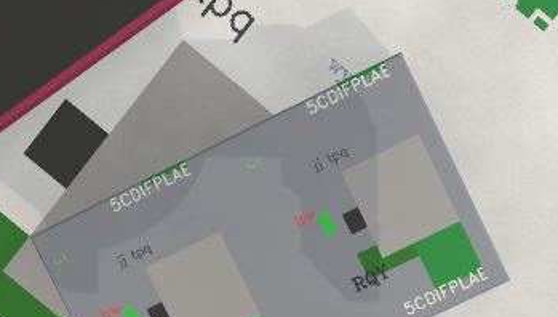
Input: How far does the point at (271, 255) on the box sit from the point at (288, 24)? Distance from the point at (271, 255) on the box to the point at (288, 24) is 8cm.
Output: That's given as 8cm.
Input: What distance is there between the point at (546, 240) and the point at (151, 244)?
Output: Straight line: 12cm.
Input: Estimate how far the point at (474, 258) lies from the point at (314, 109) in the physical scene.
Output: Straight line: 6cm.
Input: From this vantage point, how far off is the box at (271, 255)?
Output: The camera is 23cm from the box at (271, 255).
